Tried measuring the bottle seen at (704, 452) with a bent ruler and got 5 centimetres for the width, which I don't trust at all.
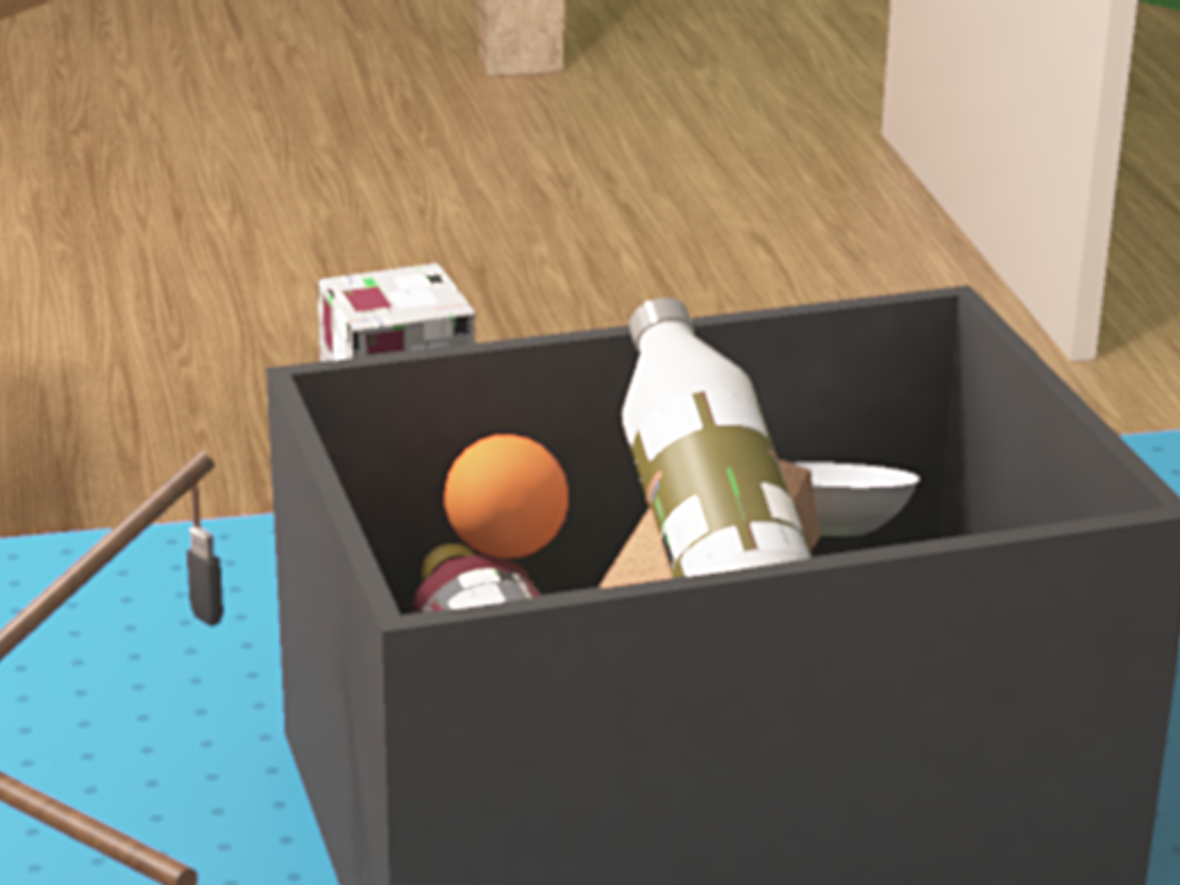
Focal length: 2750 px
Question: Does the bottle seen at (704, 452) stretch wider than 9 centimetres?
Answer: No

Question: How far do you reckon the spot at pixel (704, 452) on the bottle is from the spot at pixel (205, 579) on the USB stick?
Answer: Straight-line distance, the spot at pixel (704, 452) on the bottle to the spot at pixel (205, 579) on the USB stick: 24 centimetres.

